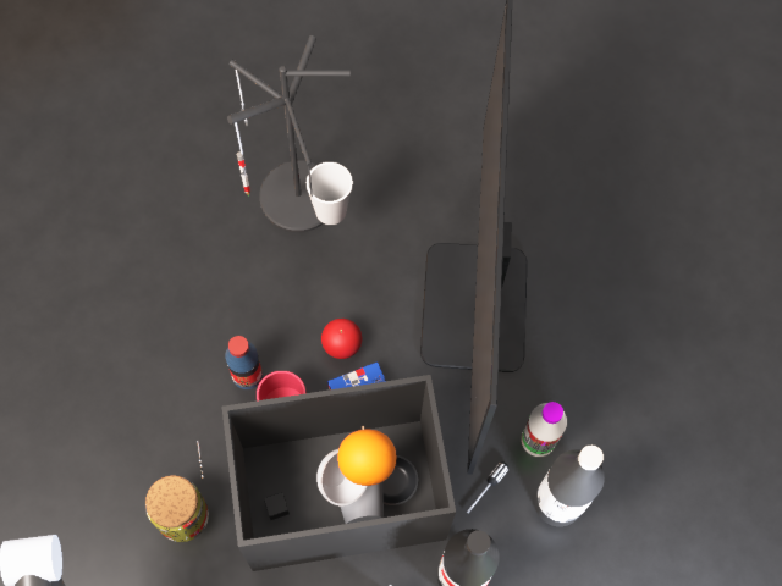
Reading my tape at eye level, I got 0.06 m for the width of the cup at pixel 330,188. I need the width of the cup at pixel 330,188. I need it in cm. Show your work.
Actual size = 6.0 cm (as stated)
So the width is 6.0 cm.
